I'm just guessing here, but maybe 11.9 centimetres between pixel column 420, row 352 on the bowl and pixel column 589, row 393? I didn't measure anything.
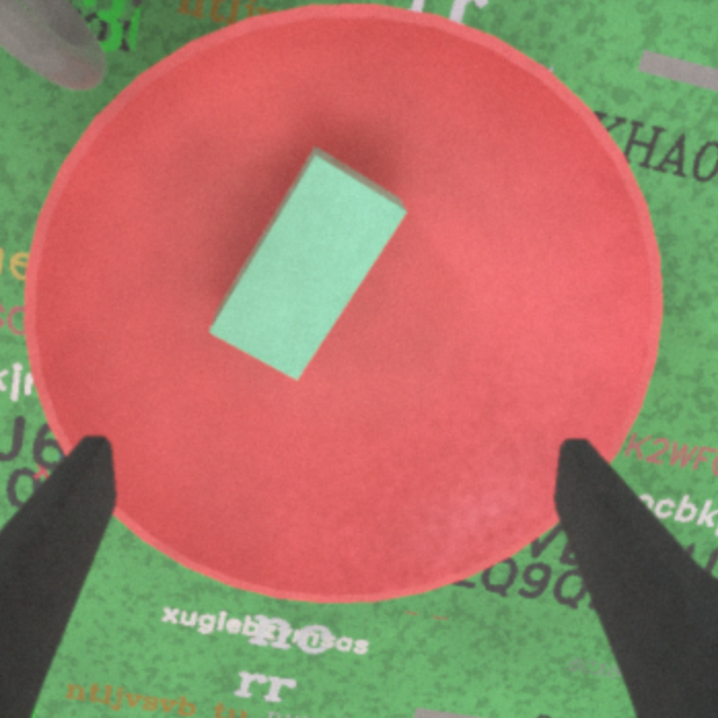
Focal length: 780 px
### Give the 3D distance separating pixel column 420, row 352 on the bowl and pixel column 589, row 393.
Estimated: 5.5 centimetres.

